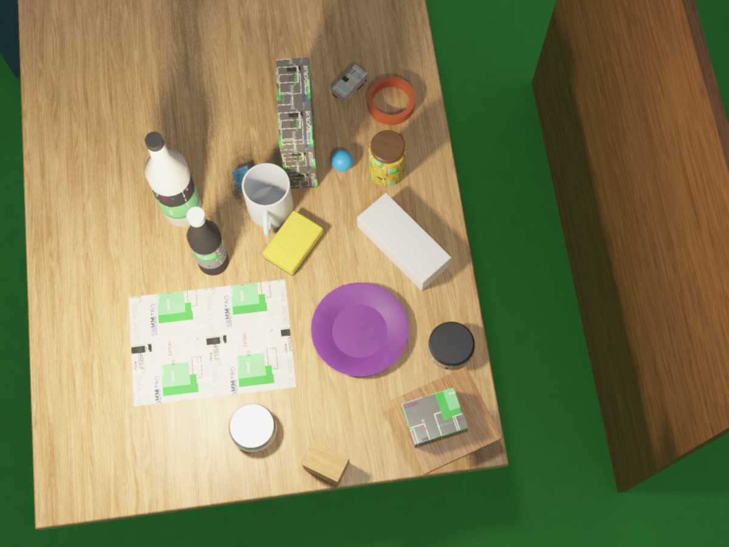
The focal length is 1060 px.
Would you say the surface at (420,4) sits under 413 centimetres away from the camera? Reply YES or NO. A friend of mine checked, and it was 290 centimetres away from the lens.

YES.

